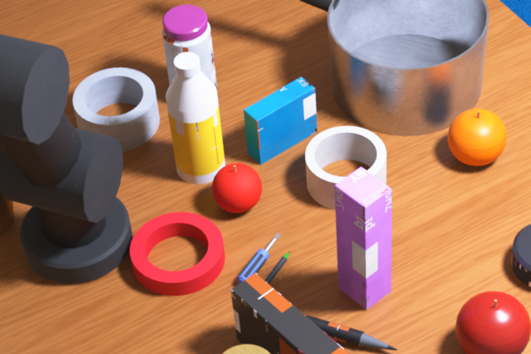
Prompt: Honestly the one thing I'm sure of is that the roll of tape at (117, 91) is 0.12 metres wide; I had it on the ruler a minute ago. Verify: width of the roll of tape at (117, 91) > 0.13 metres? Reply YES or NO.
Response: NO

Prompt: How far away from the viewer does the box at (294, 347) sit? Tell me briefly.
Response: The camera is 1.78 metres from the box at (294, 347).

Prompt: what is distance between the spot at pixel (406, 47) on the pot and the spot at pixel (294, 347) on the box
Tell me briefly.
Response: It comes to 0.67 metres.

